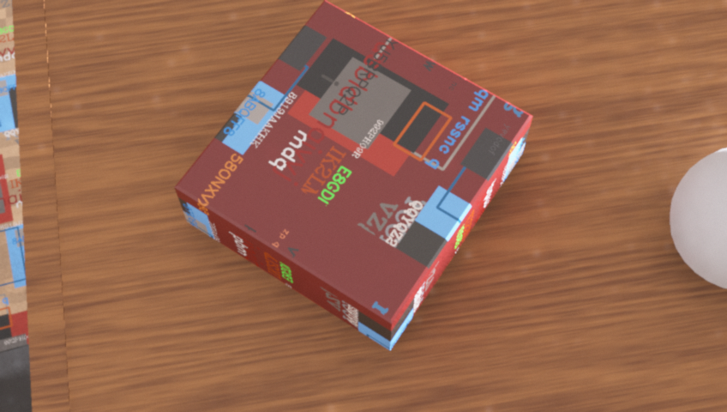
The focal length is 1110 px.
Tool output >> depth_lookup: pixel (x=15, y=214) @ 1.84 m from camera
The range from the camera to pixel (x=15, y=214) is 1.84 m.
